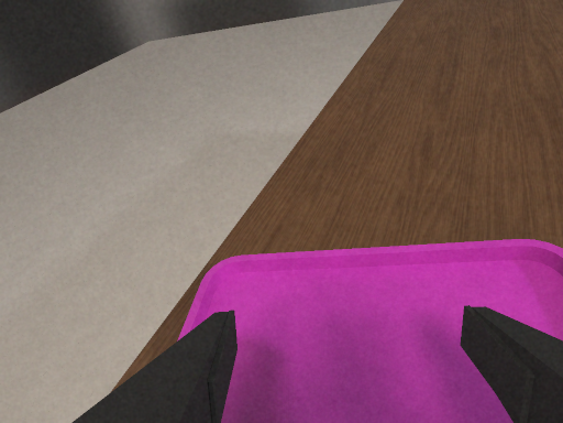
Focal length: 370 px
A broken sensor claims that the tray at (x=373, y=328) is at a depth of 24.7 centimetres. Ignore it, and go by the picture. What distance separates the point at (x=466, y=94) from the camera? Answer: 35.5 centimetres
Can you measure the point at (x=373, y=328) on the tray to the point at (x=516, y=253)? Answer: 8.4 centimetres
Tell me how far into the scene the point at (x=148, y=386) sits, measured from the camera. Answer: 7.5 centimetres
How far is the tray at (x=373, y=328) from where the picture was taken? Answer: 17.6 centimetres
